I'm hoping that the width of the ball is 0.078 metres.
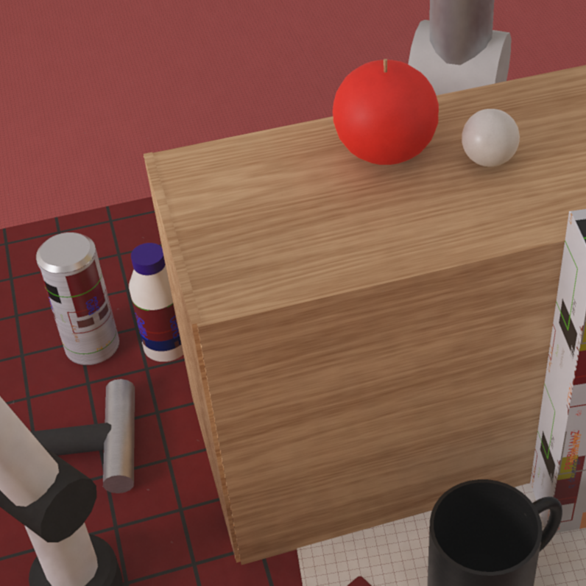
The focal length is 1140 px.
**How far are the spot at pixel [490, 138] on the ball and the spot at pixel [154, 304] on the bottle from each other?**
0.39 metres

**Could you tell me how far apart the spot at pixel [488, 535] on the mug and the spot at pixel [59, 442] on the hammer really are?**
0.391 metres

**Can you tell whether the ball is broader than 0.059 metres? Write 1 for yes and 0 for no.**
0

